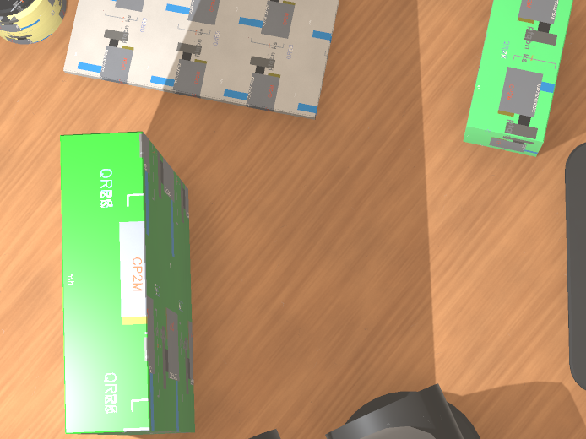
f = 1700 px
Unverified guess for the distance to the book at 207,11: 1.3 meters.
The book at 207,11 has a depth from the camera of 1.51 meters.
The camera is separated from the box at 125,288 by 1.21 meters.
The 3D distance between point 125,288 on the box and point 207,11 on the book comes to 0.39 meters.
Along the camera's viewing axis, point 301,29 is 1.51 meters out.
